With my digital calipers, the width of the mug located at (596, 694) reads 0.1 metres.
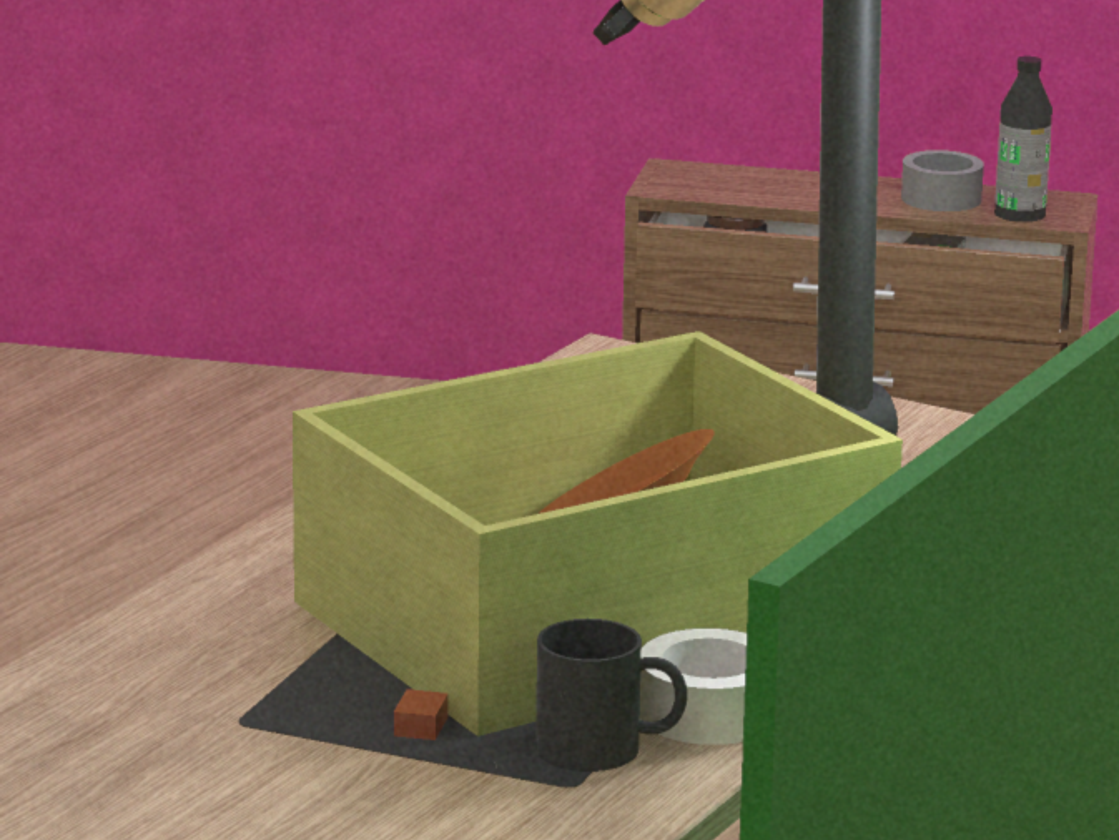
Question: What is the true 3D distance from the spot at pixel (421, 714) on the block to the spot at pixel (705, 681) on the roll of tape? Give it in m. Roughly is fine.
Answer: roughly 0.2 metres

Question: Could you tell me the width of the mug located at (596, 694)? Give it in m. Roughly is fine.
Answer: 0.1 metres

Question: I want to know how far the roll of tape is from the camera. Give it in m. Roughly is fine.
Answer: roughly 2.6 metres

